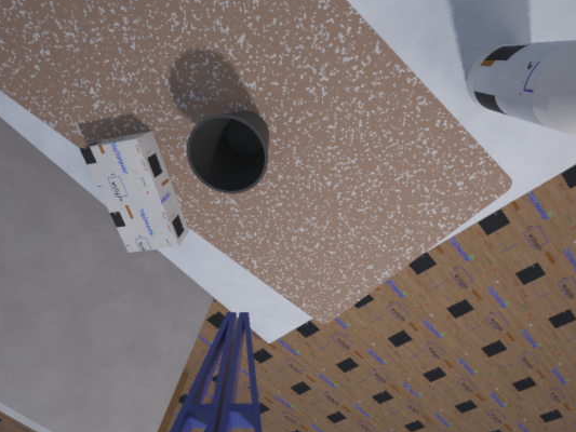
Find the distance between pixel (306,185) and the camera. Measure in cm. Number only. 38.8
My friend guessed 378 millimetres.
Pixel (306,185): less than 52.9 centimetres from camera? Yes
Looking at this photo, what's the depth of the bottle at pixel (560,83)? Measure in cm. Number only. 19.9
